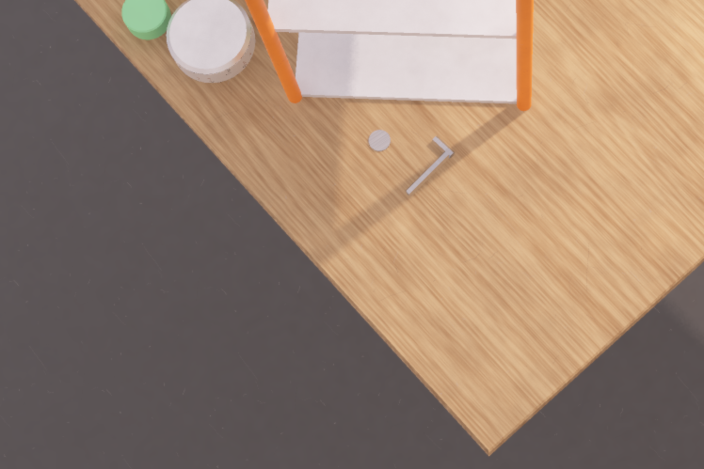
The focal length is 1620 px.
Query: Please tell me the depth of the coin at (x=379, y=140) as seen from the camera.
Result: About 5.2 ft from the camera.
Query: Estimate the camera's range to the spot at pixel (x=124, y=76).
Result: Somewhere near 8 ft.
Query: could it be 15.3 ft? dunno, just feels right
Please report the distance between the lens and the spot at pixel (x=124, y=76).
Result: I'd say 8 ft.
